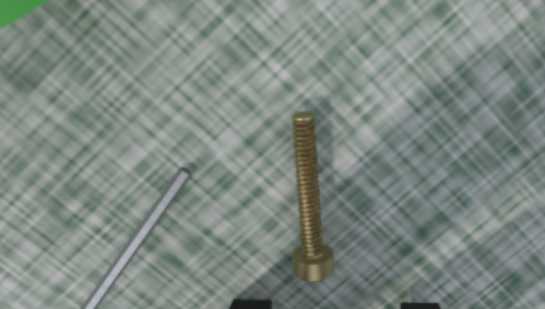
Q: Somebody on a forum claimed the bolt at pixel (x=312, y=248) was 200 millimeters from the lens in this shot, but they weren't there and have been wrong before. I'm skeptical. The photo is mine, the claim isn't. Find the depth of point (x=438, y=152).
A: 156 millimeters
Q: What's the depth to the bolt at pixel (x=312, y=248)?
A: 158 millimeters
